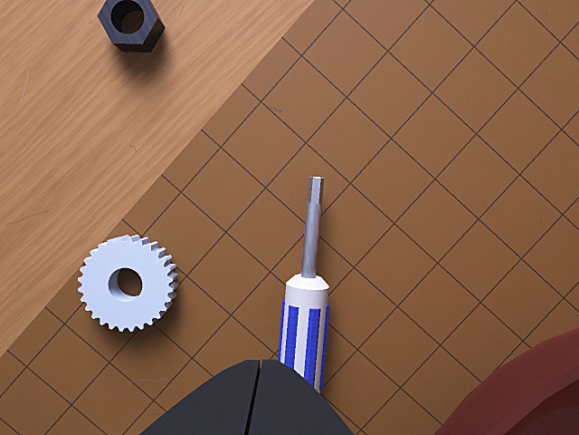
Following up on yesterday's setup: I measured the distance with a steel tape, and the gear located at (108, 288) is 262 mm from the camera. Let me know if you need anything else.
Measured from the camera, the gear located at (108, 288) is 262 mm away.
